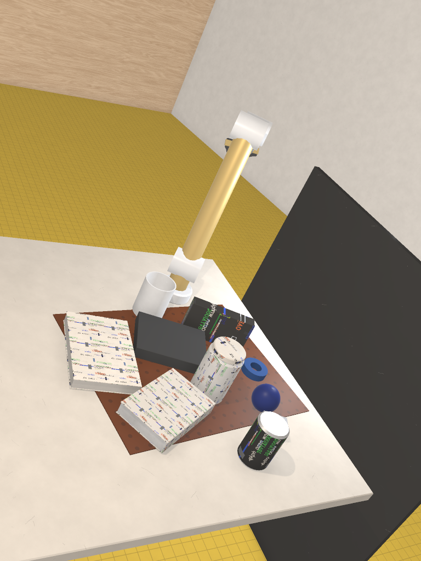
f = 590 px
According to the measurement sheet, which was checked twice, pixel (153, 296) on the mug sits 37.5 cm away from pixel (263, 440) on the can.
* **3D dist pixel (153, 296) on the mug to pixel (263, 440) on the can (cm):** 37.5
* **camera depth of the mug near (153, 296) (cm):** 118.9
